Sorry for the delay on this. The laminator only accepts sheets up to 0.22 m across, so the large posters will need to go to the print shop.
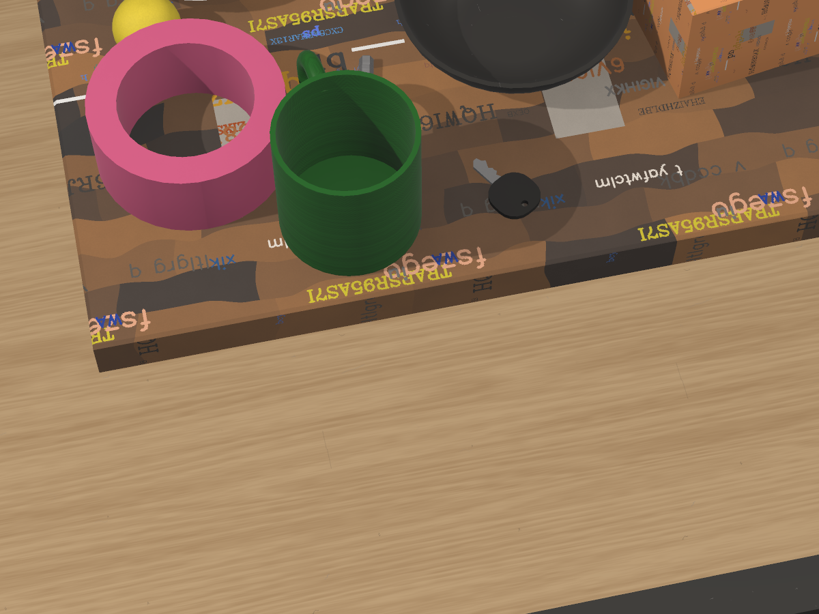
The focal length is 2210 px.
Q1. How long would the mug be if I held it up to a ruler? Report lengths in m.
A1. Looks like 0.11 m.

